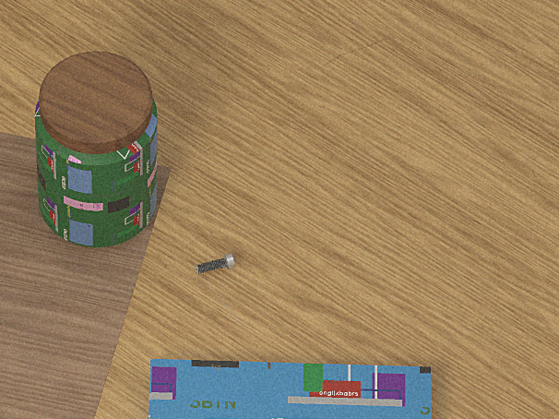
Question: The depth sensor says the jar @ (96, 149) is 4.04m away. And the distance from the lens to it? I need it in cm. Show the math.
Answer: Distance ≈ 404.0 cm (as stated)
There's nothing to calculate: the depth is 404.0 cm.
